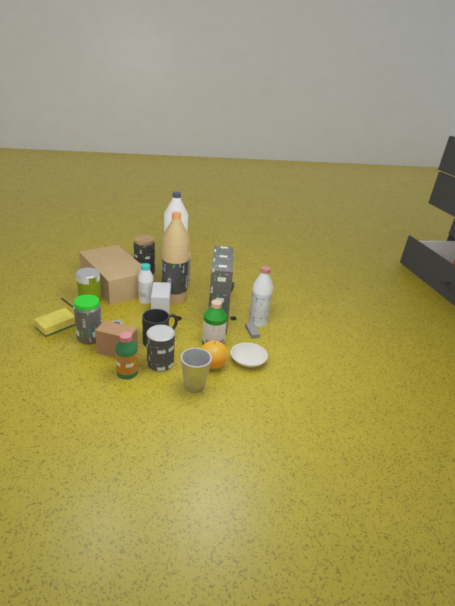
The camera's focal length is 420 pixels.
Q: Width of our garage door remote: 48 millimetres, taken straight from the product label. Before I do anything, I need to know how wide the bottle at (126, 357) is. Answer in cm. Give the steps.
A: Depth ≈ 107.2 cm
Endpoints: (116, 356), (137, 355)
Size in the image = √((137 − 116)² + (356 − 355)²) = 21 px
Real size = depth × size in the image ÷ focal length = 107.2 × 21 ÷ 420 = 5.4 cm
